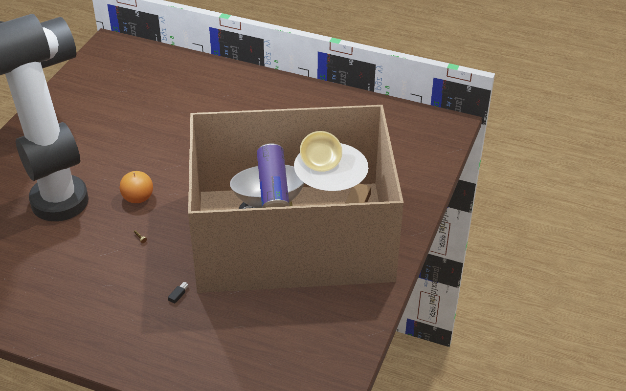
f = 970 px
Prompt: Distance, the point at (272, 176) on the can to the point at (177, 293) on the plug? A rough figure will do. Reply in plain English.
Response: The distance from the point at (272, 176) on the can to the point at (177, 293) on the plug is 0.3m.

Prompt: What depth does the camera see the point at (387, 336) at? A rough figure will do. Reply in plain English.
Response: The point at (387, 336) has a depth from the camera of 1.9m.

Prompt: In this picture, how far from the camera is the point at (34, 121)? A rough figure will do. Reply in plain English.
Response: Seen from the camera, the point at (34, 121) lies at a depth of 2m.

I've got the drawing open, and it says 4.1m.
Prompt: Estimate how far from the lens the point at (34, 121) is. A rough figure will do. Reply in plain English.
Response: The distance between the lens and the point at (34, 121) is 4.1m.

